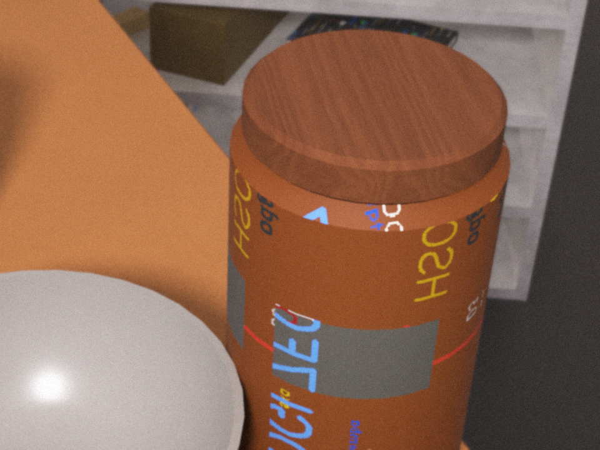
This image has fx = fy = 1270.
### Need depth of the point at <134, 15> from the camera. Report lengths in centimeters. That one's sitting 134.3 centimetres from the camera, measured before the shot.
The camera is 134.3 centimetres from the point at <134, 15>.

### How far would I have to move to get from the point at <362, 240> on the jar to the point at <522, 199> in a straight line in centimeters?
I get 106.6 centimetres.

